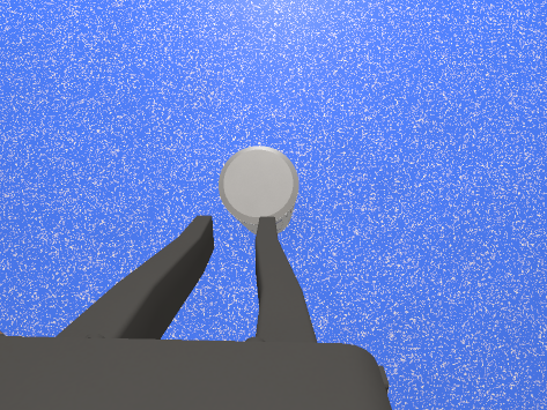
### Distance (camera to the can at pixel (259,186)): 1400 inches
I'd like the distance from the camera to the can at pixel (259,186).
1400 inches can't be right. It looks like about 8.4 inches.

